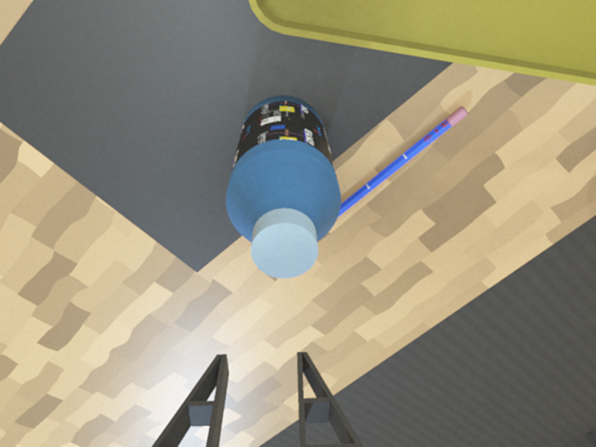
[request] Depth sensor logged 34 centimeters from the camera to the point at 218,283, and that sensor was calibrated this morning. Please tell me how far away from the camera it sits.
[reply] 34 centimeters.
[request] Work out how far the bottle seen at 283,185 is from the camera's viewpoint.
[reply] Approximately 18.1 centimeters.
